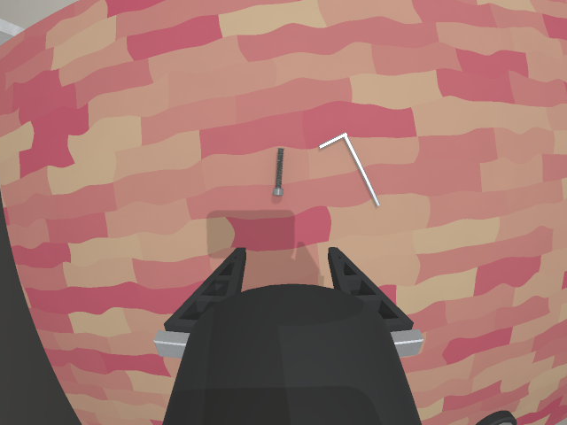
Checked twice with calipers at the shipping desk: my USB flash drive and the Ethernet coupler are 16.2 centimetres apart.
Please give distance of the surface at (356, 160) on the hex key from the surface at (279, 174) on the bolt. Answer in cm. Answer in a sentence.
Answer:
A string stretched from the surface at (356, 160) on the hex key to the surface at (279, 174) on the bolt would measure 7 centimetres.
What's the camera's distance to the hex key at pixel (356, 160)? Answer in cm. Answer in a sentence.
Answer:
The range from the camera to the hex key at pixel (356, 160) is 27.1 centimetres.
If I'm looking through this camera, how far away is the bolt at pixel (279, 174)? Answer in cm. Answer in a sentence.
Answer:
The camera sees the bolt at pixel (279, 174) at a depth of 27.3 centimetres.
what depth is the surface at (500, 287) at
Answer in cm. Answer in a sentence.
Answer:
The z-distance from the camera to the surface at (500, 287) is 29 centimetres.
